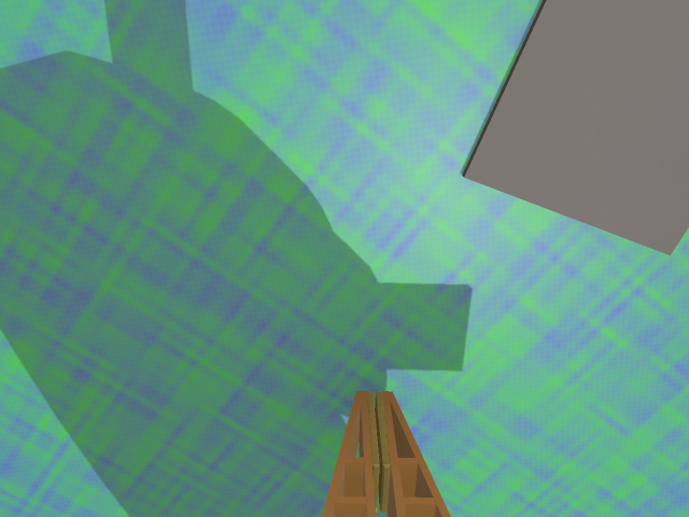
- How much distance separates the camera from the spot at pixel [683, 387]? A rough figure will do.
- ~6 inches
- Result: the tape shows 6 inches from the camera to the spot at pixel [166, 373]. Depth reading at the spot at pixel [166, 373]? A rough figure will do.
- 6 inches
